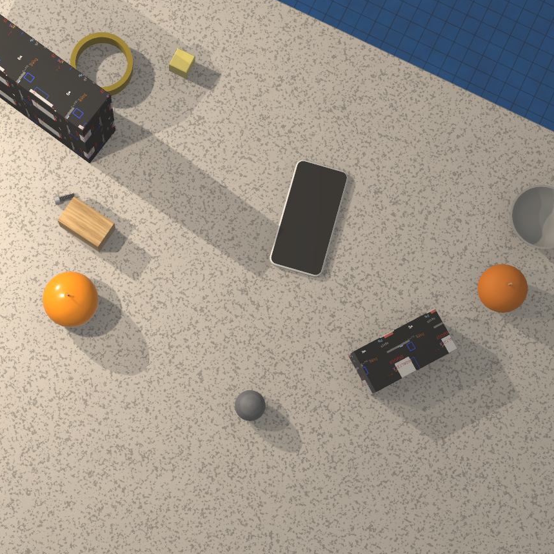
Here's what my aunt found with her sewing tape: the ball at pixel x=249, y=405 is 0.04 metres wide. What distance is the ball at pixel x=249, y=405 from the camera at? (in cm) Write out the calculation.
Physical size = 4.0 cm, as given
Endpoints: (235, 405), (265, 405)
Size in pixels = 265 - 235 = 30 px
Focal length: about 1190 px
Distance = focal length * physical size / size in pixels = 1190 * 4.0 / 30 = 158.7 cm
